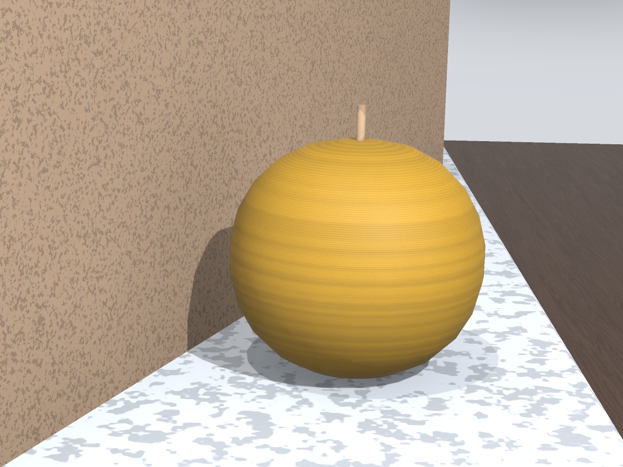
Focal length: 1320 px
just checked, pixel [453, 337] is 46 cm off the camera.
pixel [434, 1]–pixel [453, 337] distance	34.4 cm
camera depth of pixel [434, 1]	75.8 cm
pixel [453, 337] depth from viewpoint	46 cm
